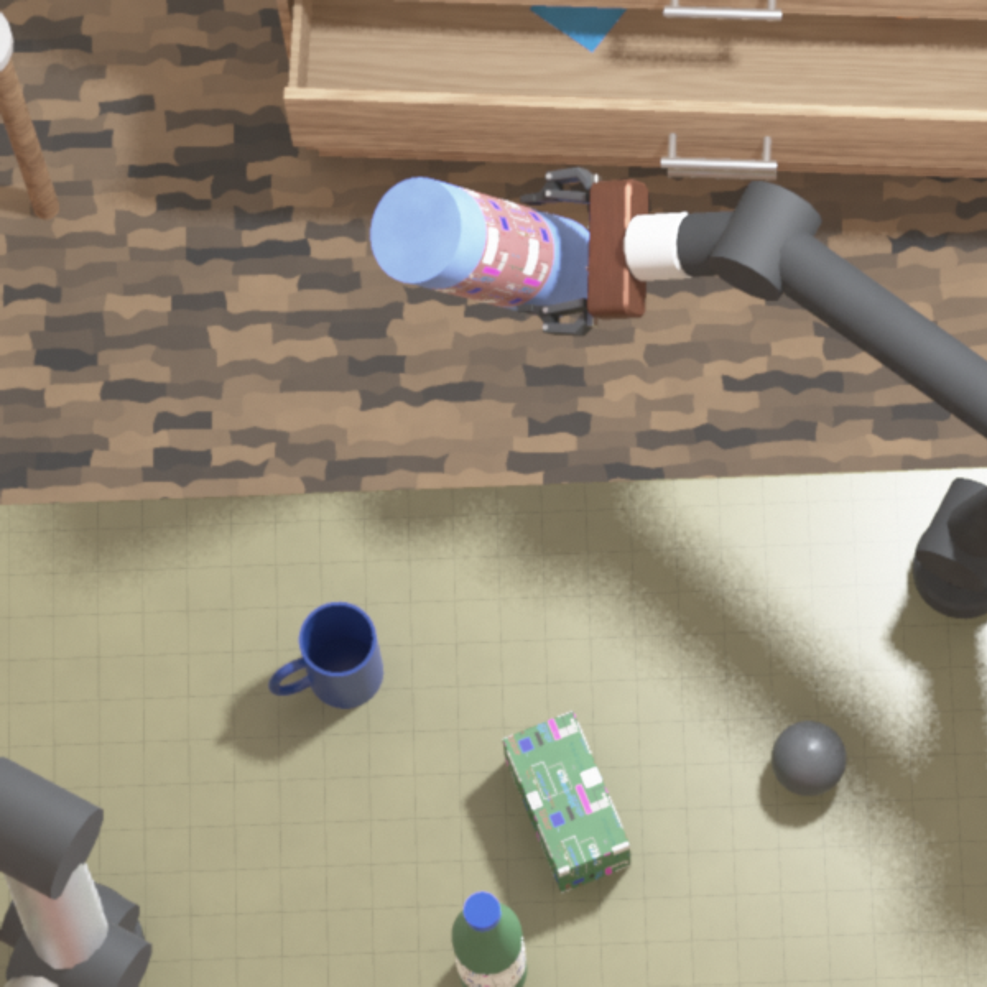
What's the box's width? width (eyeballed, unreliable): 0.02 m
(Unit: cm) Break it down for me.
Distance from the camera ~ 460.0 cm
Edge pixels: (530, 817), (605, 786)
Span in pixels = sqrt((605 - 530)**2 + (817 - 786)**2) = 81 px
Focal length ~ 5300 px
True span = distance from the camera * span in pixels / focal length = 460.0 * 81 / 5300 = 7.0 cm
